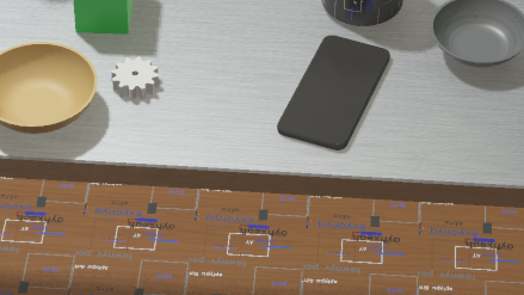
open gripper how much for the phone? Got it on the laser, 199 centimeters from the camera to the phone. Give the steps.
Distance from the camera ≈ 199.0 cm, as given
Edge pixels: (303, 76), (364, 107)
Apparent size = √((364 - 303)² + (107 - 76)²) = 68 px
Focal length ≈ 2060 px
Physical size = distance from the camera × apparent size / focal length = 199.0 × 68 / 2060 = 6.6 cm
